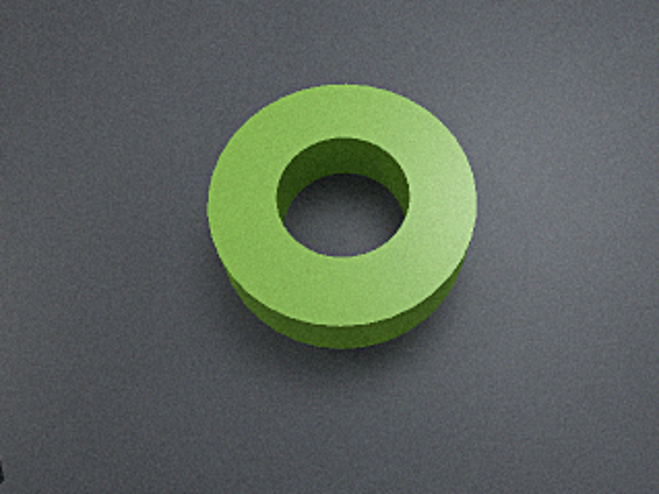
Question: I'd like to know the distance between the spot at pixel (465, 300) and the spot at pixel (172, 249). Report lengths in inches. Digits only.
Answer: 3

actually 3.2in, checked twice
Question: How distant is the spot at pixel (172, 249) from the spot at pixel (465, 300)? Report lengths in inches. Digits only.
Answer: 3.2

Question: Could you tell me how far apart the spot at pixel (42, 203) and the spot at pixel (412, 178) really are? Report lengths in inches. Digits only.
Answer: 4.1

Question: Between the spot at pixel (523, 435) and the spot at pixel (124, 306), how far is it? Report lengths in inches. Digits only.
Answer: 4.2

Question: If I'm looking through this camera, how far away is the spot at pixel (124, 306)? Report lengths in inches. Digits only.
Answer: 8.1

